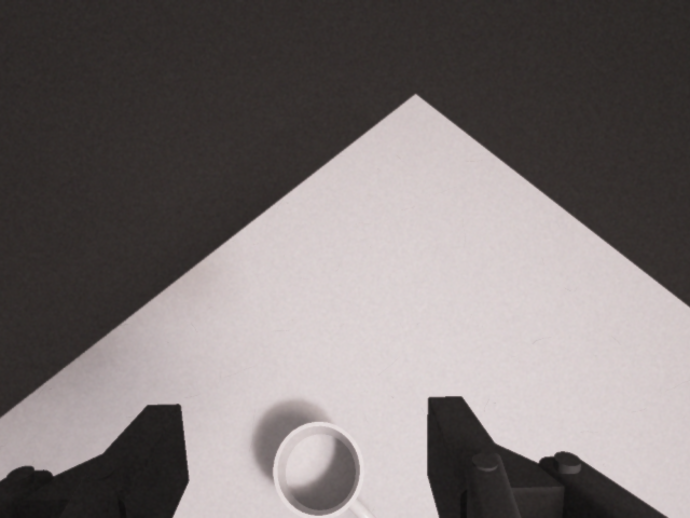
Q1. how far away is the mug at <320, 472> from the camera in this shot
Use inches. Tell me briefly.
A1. Maybe 17.6 in.

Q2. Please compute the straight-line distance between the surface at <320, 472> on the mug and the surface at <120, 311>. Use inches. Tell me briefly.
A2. roughly 47.4 in

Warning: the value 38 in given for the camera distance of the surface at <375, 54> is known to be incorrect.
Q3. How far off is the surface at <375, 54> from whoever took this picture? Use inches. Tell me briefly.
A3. Maybe 74.8 in.

